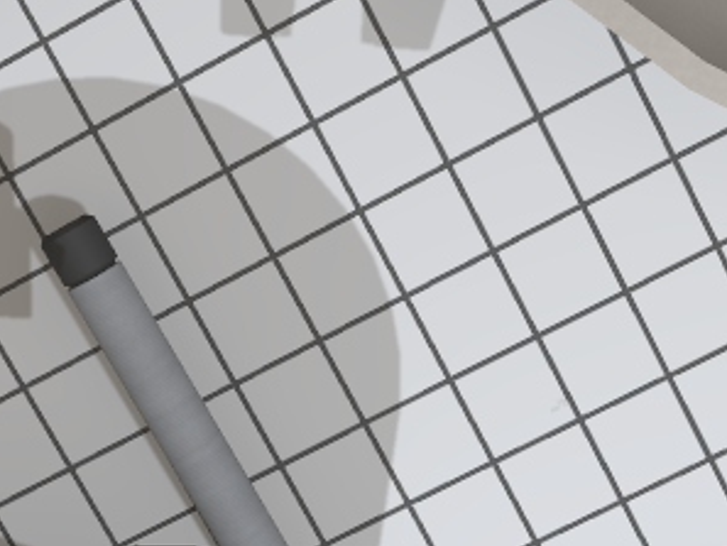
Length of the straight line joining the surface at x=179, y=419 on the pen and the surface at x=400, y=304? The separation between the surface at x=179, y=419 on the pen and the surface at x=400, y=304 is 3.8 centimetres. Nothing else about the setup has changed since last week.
3.8 centimetres.
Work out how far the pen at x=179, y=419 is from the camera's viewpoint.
19.7 centimetres.
